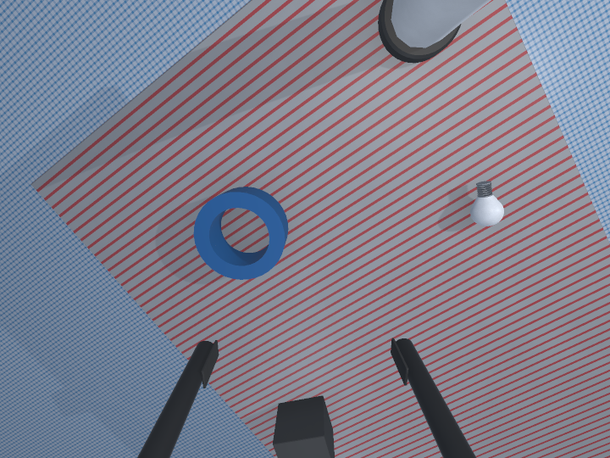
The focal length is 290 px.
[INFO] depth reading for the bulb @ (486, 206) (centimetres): 36.4
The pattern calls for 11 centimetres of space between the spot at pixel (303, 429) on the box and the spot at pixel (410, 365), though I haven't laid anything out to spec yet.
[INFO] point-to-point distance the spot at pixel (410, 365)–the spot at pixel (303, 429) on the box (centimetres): 38.6
